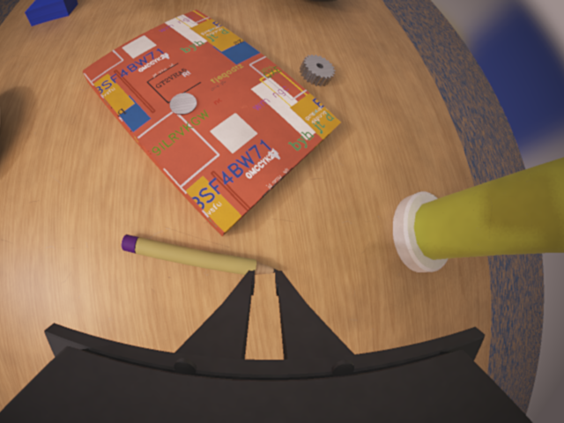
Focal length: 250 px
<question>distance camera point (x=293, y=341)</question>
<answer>approximately 6.2 centimetres</answer>
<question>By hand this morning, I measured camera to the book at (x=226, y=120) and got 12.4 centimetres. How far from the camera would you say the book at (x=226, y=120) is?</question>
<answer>12.4 centimetres</answer>
